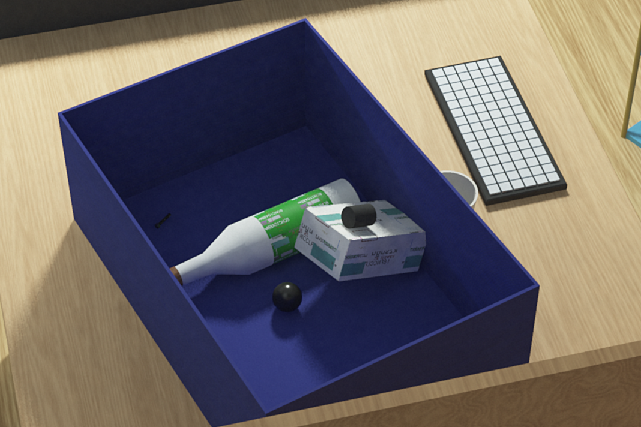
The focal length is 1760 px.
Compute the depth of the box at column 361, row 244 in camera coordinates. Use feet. 7.9
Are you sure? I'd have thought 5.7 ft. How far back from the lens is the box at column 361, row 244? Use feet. 7.9
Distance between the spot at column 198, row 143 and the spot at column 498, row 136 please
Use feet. 1.5
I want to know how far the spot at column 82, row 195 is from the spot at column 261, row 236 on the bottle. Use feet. 0.9
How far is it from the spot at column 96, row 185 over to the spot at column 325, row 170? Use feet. 1.4
